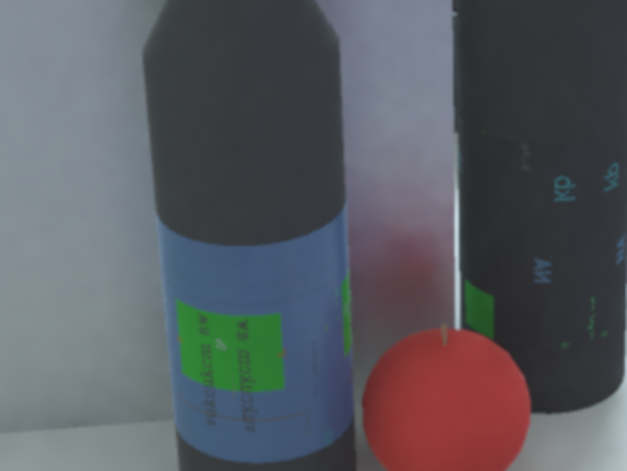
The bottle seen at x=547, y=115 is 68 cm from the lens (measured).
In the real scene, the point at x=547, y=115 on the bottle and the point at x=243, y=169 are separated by 12.4 cm, point to point.
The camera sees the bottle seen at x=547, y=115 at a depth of 68 cm.
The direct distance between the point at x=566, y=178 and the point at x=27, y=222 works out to 19.3 cm.
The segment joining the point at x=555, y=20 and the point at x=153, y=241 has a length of 16.6 cm.
